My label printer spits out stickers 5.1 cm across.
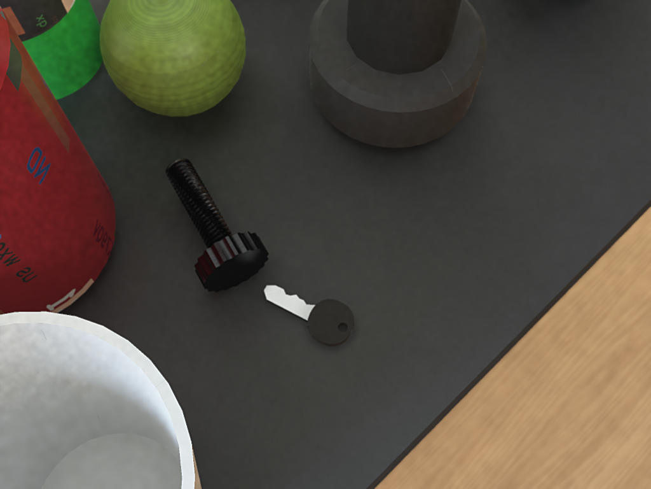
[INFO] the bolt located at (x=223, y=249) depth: 25.8 cm
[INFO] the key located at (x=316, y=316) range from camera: 27.2 cm
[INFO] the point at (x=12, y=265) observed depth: 22.8 cm
